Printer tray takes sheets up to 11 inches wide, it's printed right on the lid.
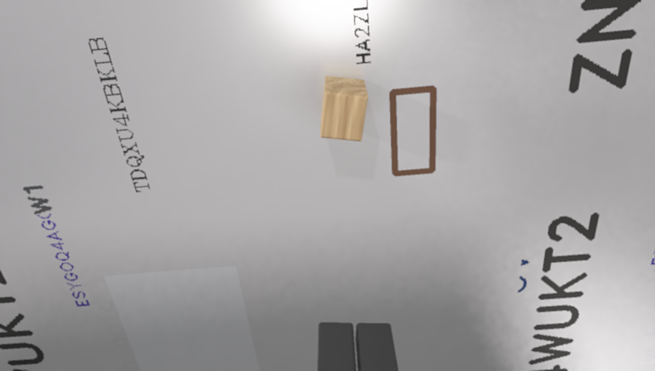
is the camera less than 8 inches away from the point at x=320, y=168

no

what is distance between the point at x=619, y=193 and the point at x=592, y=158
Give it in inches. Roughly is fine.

1

